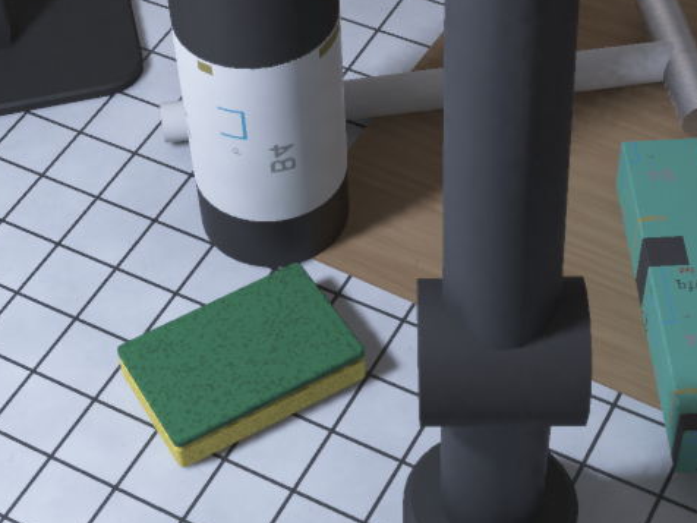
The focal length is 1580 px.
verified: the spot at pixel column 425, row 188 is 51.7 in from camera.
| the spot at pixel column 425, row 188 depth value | 51.7 in |
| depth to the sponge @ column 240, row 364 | 45.8 in |
